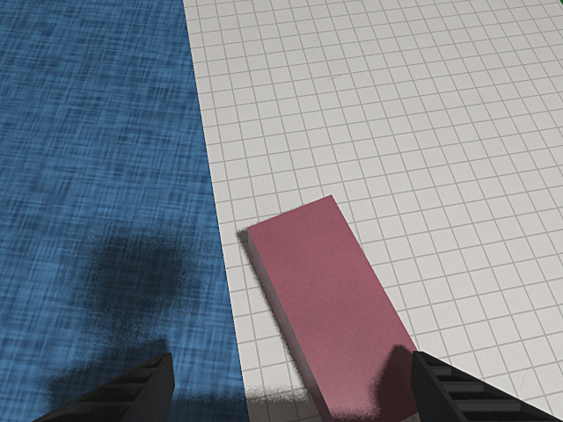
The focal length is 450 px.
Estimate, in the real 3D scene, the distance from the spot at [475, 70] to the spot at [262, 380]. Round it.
Roughly 8 inches.
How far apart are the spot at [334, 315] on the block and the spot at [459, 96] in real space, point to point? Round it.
Roughly 6 inches.
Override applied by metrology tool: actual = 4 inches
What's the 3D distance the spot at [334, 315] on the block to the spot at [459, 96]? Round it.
4 inches.
